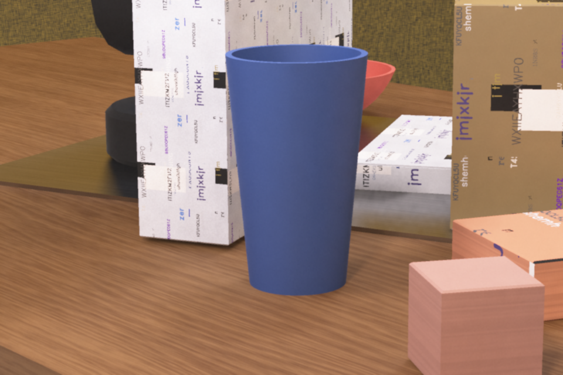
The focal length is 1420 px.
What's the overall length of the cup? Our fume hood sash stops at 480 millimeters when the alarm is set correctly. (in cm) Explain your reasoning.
Distance ≈ 68.3 cm
Opposite edges: (296, 44), (296, 295)
Size in pixels = 295 - 44 = 251 px
Actual size = distance · size in pixels / focal length = 68.3 · 251 / 1420 = 12.1 cm
